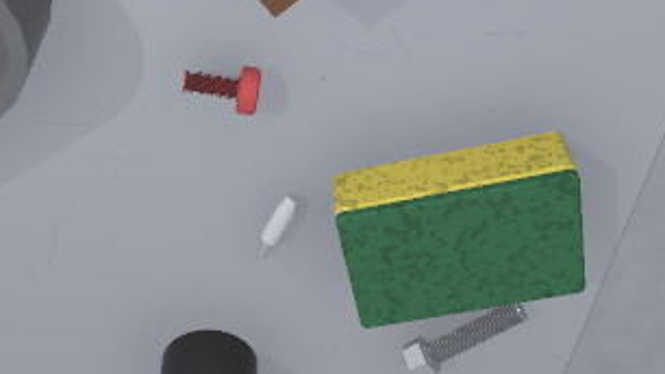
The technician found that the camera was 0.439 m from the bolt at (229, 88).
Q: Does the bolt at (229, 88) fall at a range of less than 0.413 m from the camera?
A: No.
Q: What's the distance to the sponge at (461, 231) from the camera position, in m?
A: Around 0.459 m.
